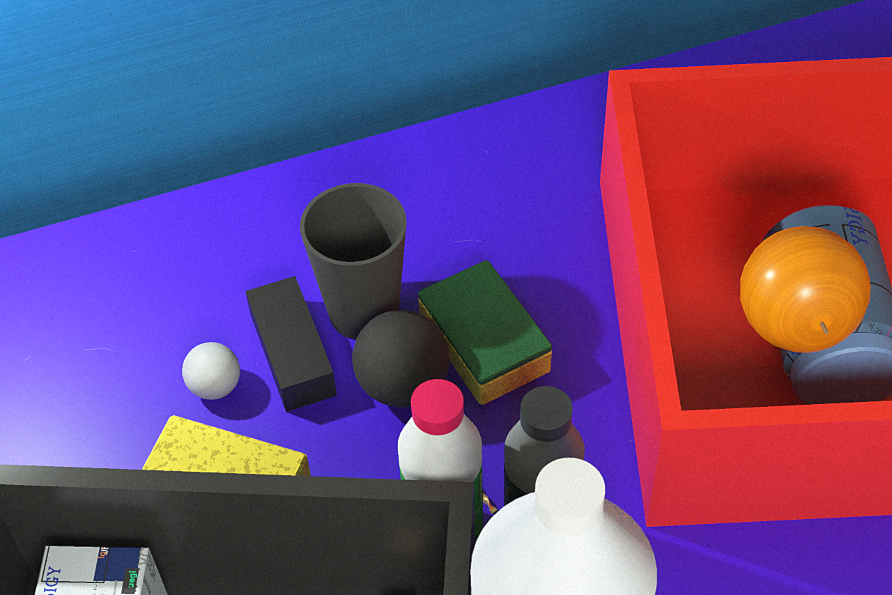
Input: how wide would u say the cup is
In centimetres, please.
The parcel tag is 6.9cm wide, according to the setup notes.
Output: 6.6cm
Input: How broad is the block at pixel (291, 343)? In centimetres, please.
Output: 3.9cm
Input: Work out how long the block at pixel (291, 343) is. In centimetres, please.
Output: 9.4cm
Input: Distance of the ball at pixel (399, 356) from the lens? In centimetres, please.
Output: 99.2cm
